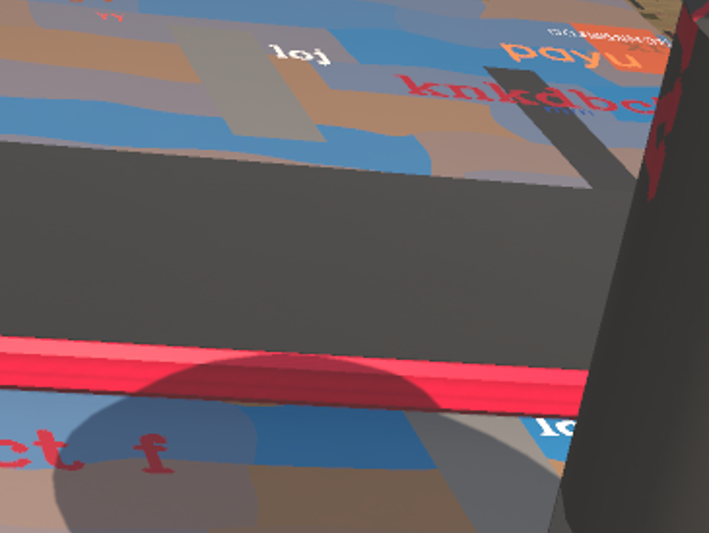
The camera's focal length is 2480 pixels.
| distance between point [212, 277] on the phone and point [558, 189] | 8.7 cm. |
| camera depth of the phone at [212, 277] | 37.2 cm. |
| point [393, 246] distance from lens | 39.7 cm. |
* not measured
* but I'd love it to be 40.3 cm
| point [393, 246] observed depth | 39.7 cm. |
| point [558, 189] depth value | 43.5 cm. |
